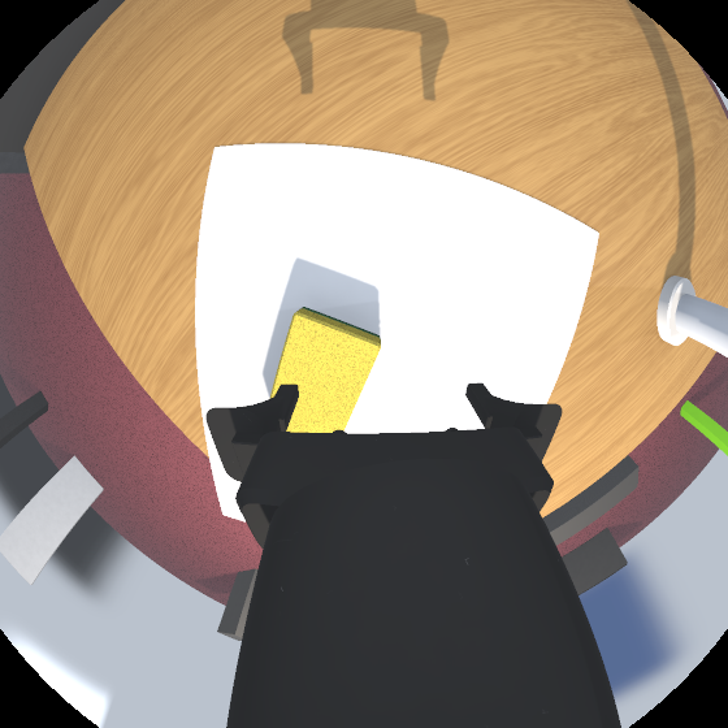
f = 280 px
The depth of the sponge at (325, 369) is 223 mm.
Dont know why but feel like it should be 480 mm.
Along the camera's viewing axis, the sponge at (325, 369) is 223 mm out.
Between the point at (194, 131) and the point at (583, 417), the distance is 522 mm.
